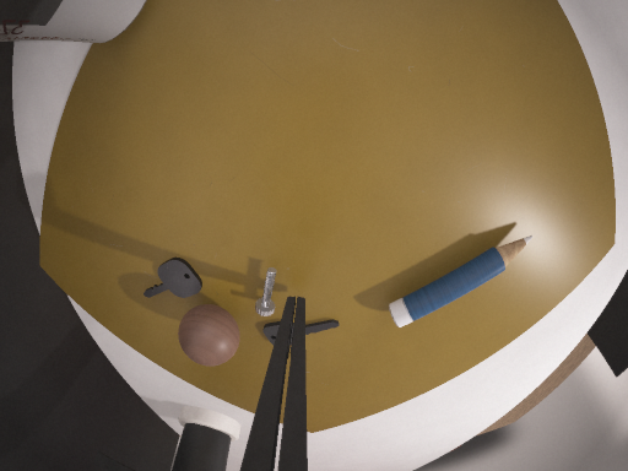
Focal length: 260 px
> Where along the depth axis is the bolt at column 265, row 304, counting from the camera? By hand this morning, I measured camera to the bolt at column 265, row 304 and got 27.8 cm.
27.8 cm
